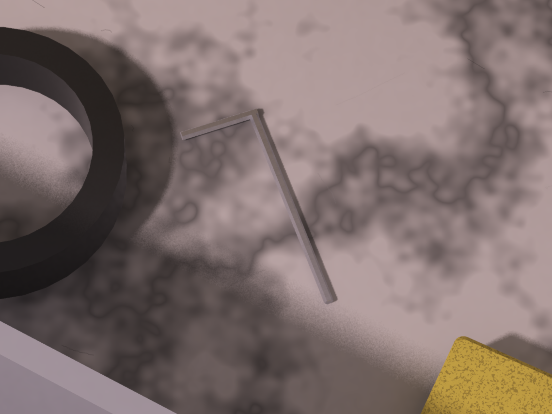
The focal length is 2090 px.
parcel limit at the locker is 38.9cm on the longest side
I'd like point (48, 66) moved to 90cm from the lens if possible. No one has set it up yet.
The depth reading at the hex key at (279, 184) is 76.9cm.
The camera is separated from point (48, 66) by 76.3cm.
